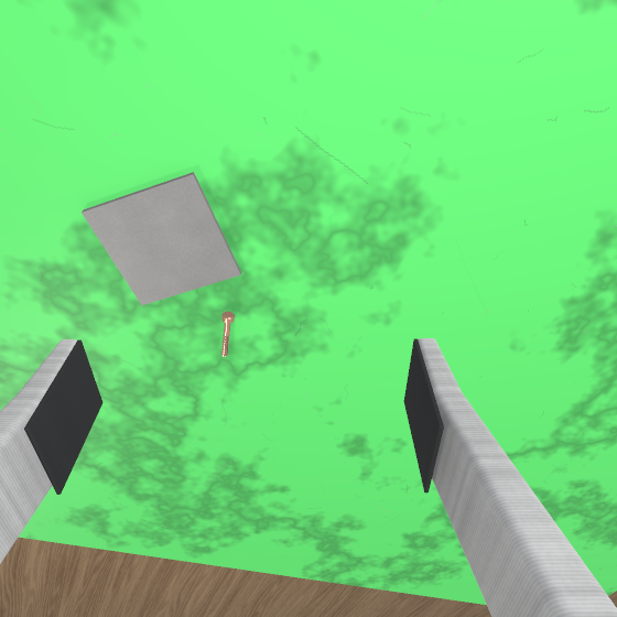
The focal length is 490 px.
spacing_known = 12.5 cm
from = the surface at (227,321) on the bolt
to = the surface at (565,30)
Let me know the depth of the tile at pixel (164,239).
About 14.7 cm.
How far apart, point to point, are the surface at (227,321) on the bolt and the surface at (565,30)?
12.5 cm.
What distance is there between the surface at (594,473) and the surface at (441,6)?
About 21.9 cm.
